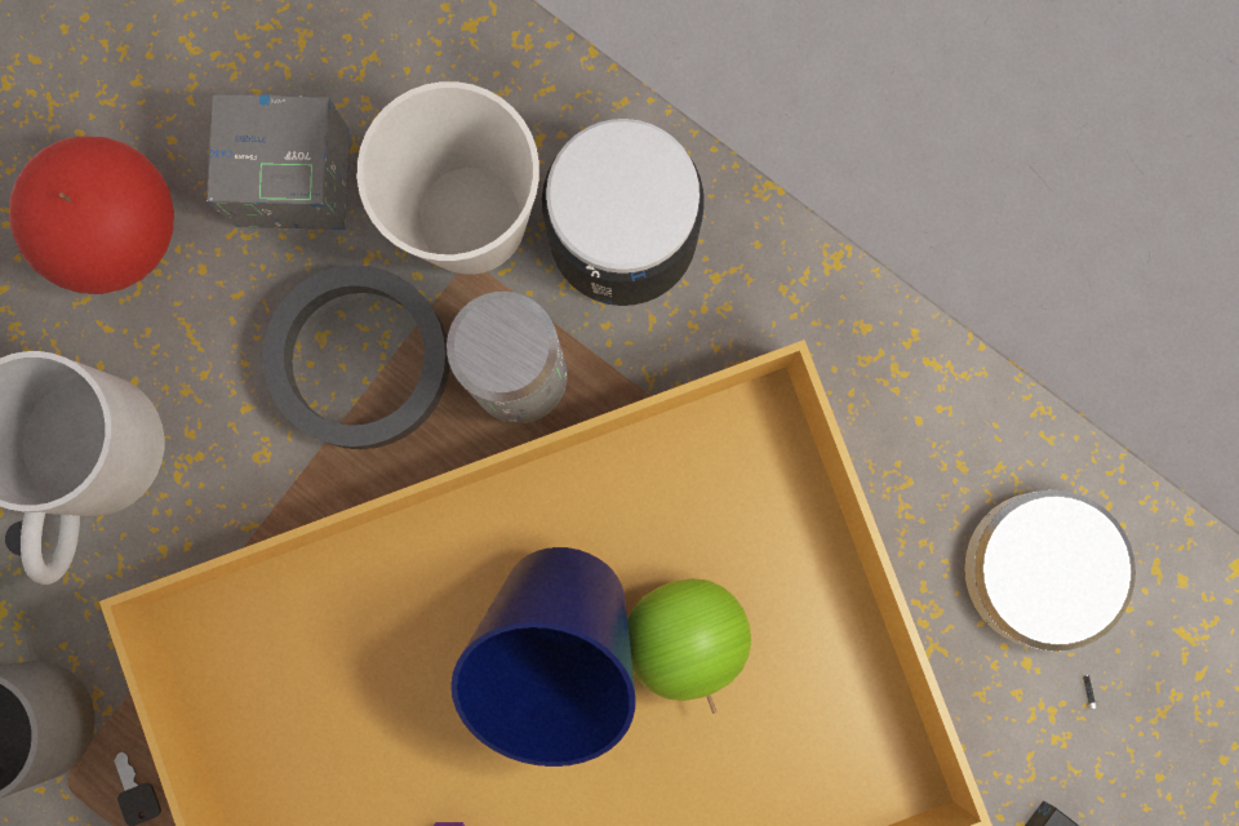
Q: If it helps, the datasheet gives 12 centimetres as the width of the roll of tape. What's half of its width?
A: 6 centimetres
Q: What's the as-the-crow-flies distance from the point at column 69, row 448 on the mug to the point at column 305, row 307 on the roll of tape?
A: 18.3 centimetres
